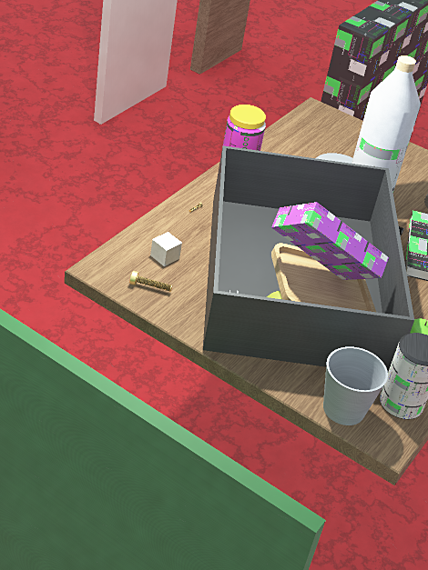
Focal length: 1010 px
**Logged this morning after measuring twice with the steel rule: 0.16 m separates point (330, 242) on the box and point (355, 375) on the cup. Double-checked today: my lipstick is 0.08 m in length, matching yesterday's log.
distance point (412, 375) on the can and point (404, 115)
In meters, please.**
0.4 m.

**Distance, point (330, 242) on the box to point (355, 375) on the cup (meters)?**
0.16 m.

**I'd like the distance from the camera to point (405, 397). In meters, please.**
1.16 m.

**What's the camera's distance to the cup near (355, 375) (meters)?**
1.19 m.

